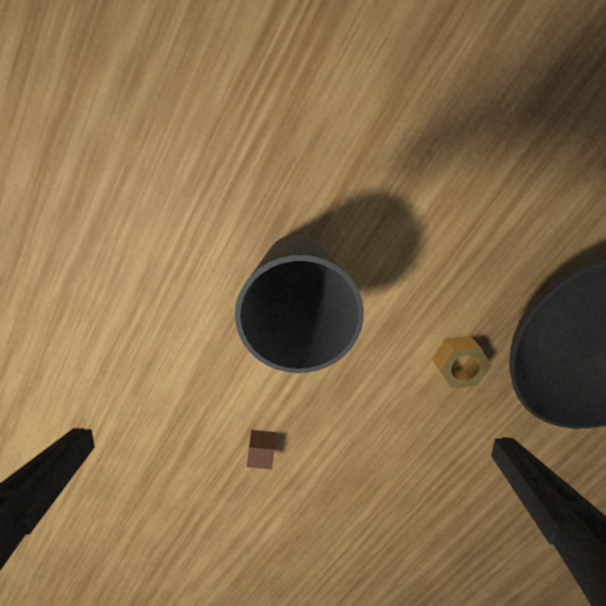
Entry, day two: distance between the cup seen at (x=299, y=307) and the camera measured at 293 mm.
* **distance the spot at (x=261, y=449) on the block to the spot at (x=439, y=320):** 196 mm.
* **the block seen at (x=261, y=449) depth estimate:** 350 mm.
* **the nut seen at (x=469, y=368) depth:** 343 mm.
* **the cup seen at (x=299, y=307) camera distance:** 293 mm.
